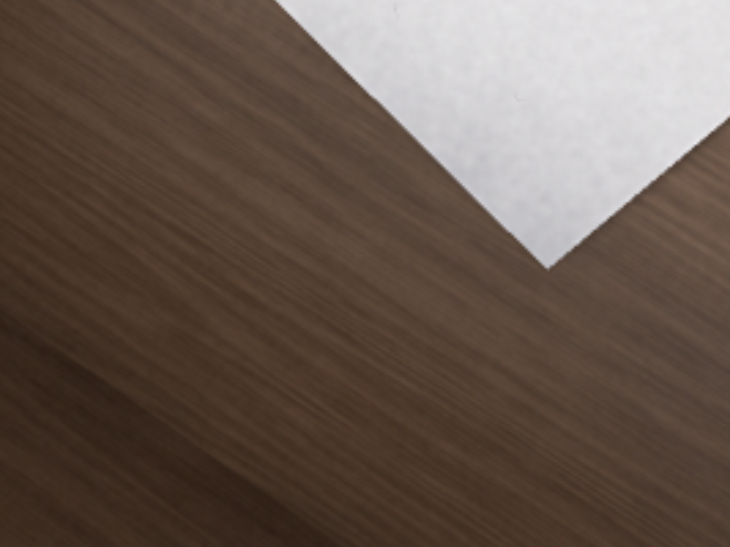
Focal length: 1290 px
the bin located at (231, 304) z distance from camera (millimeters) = 224
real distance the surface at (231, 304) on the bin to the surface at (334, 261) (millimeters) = 24
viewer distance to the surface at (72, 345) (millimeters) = 245
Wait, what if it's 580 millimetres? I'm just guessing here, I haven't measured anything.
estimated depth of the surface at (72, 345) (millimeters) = 245
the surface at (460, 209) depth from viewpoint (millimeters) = 197
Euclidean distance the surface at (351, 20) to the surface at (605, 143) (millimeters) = 41
